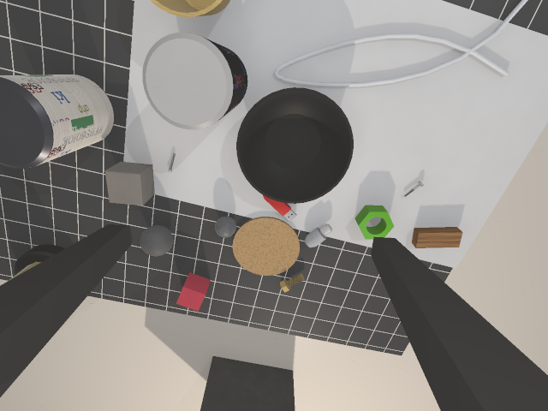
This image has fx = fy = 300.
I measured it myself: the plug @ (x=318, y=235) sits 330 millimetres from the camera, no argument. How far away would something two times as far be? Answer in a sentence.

It works out to 660 millimetres.

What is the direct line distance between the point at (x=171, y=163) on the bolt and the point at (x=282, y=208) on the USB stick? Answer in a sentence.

A straight line from the point at (x=171, y=163) on the bolt to the point at (x=282, y=208) on the USB stick would be 124 millimetres long.

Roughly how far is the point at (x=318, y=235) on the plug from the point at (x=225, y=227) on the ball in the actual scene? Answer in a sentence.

Measured point to point, the point at (x=318, y=235) on the plug and the point at (x=225, y=227) on the ball are 101 millimetres apart.

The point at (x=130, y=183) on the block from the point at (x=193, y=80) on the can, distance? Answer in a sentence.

Between the point at (x=130, y=183) on the block and the point at (x=193, y=80) on the can, the distance is 148 millimetres.

